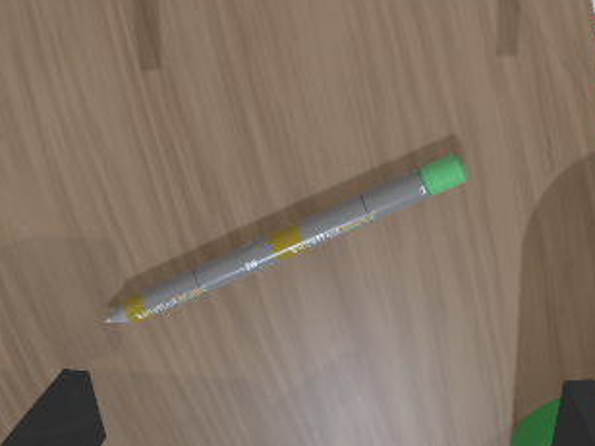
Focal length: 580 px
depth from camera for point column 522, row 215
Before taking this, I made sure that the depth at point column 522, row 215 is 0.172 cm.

0.172 cm can't be right. It looks like about 0.172 metres.

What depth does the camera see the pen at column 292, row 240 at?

0.172 metres

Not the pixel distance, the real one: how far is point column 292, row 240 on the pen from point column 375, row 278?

0.031 metres

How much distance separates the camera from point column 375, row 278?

0.183 metres

